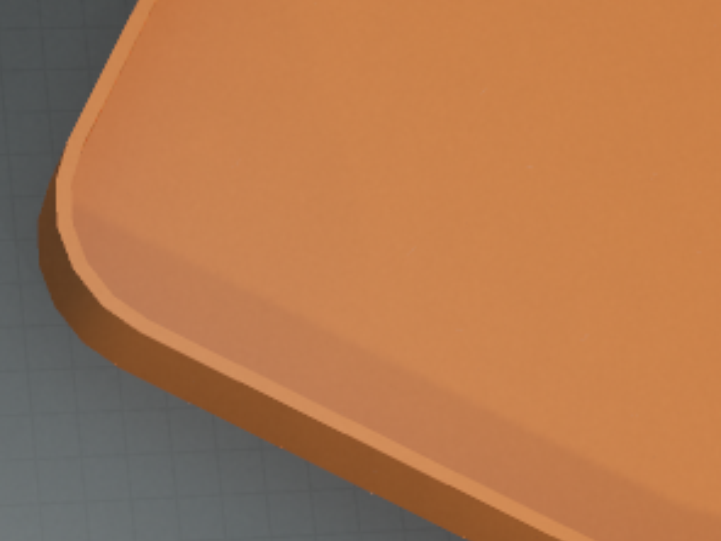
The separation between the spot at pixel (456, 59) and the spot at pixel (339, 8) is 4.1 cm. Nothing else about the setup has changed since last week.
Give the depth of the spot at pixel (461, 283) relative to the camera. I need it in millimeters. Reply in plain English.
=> In camera coordinates, the spot at pixel (461, 283) has a depth of 1051 millimeters.
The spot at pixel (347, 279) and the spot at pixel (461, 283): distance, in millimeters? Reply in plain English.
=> A string stretched from the spot at pixel (347, 279) to the spot at pixel (461, 283) would measure 37 millimeters.
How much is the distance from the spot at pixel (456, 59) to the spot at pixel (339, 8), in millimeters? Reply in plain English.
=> From the spot at pixel (456, 59) to the spot at pixel (339, 8) it is 41 millimeters.
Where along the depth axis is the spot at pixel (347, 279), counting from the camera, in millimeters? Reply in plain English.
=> In camera coordinates, the spot at pixel (347, 279) has a depth of 1042 millimeters.
